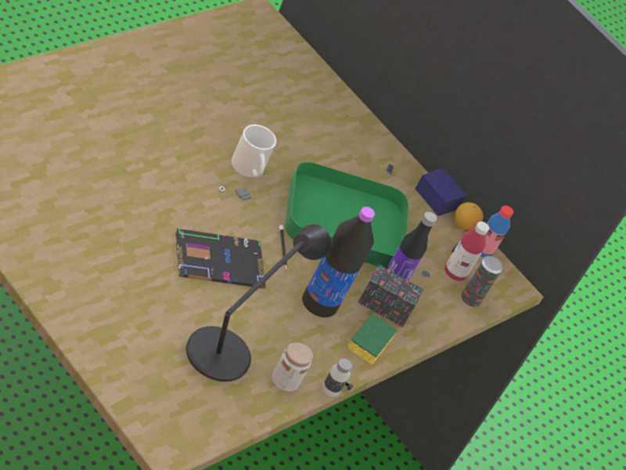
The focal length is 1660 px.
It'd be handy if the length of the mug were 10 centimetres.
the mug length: 12 centimetres
